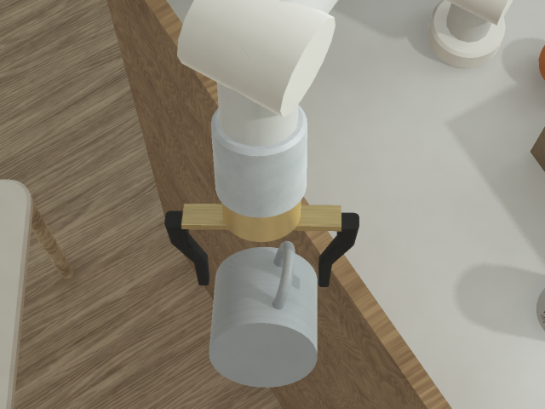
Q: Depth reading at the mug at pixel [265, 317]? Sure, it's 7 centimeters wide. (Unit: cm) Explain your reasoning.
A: Physical size ≈ 7.0 cm (given)
Edge pixels: (212, 314), (317, 314)
Apparent size = 317 − 212 = 105 px
Focal length ≈ 1070 px
Distance = focal length × physical size ÷ apparent size = 1070 × 7.0 ÷ 105 = 71.3 cm
